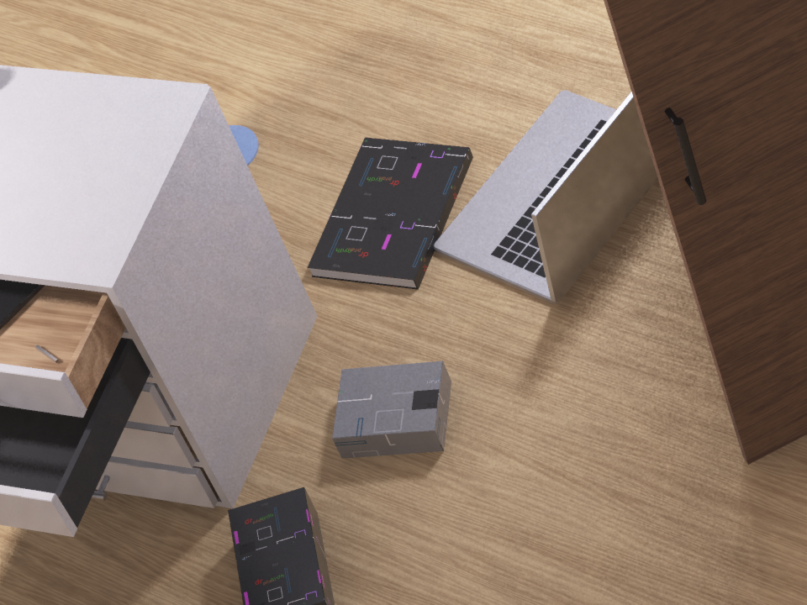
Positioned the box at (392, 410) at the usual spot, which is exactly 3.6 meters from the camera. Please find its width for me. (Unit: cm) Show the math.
Depth = 360.0 cm (your figure)
Edges: (335, 414), (448, 405)
Span in the image = sqrt((448 - 335)^2 + (414 - 405)^2) = 113 px
Focal length ≈ 2940 px
Physical span = depth * span in the image / focal length = 360.0 * 113 / 2940 = 13.8 cm
